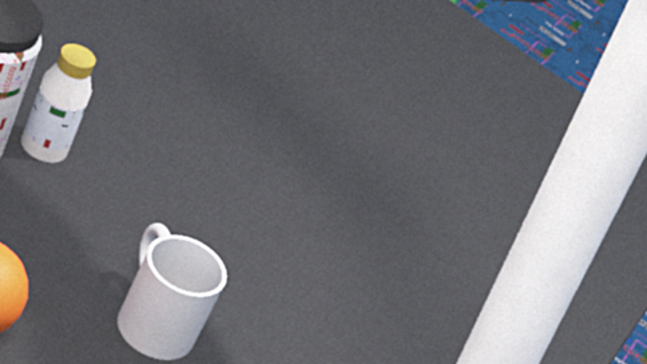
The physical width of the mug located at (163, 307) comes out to 0.2 feet.
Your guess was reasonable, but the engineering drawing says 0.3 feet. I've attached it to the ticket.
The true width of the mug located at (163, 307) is 0.3 feet.
